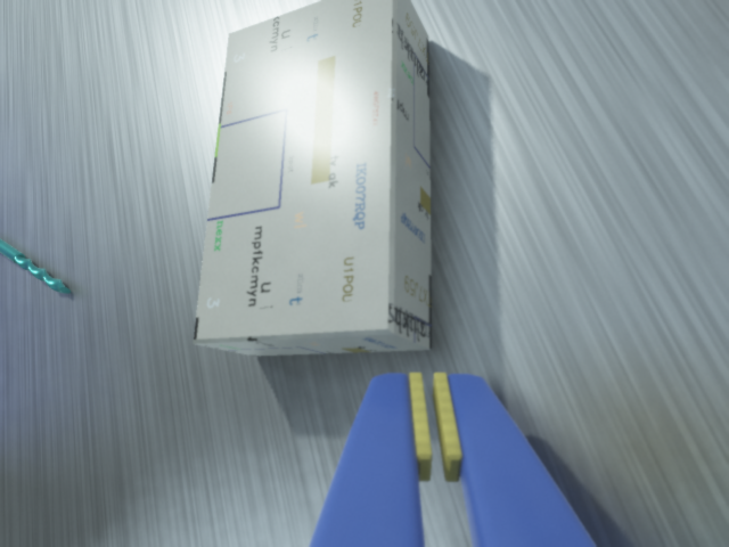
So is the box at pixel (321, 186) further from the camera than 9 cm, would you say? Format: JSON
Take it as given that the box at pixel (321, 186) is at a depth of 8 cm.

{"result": false}

